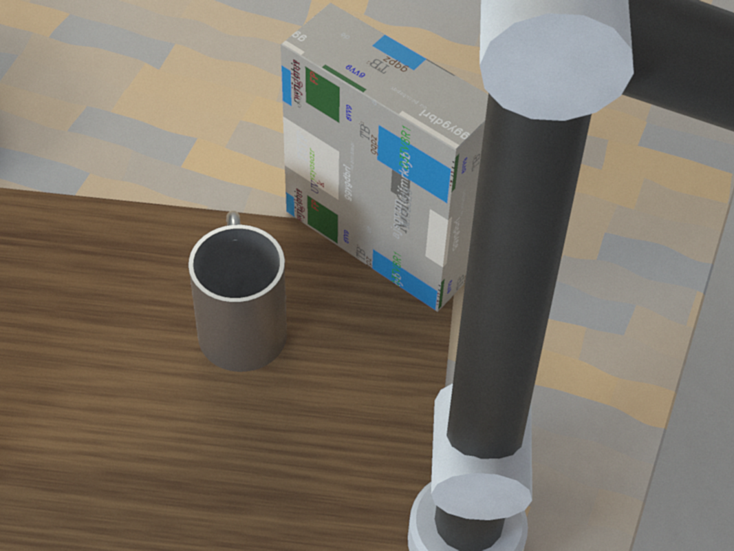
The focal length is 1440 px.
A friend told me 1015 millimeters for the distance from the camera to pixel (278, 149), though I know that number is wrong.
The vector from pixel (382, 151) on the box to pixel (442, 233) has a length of 74 millimeters.
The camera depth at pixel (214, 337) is 1054 millimeters.
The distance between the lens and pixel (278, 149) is 1215 millimeters.
